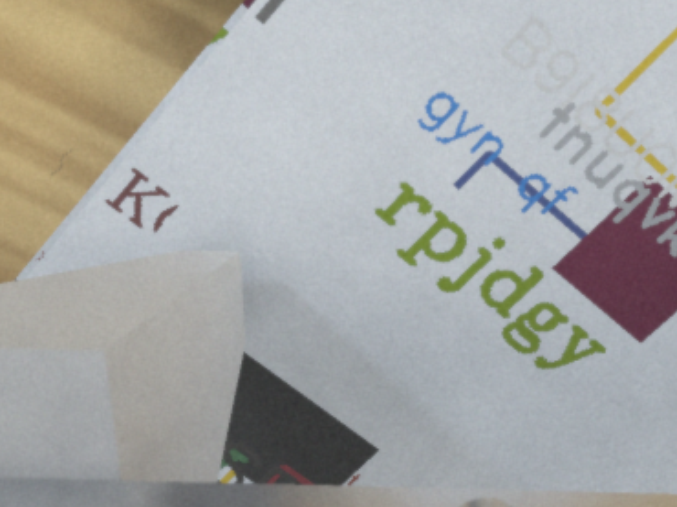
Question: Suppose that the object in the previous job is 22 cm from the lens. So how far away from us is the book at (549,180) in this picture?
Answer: 10.6 cm

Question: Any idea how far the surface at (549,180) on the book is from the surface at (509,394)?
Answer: 3.3 cm

